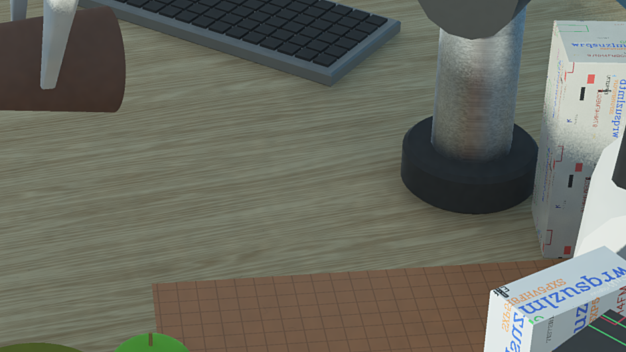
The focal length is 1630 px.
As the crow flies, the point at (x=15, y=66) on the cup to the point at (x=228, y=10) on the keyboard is 501 mm.
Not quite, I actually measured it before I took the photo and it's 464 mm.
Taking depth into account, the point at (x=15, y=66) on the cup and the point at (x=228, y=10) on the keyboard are 464 mm apart.
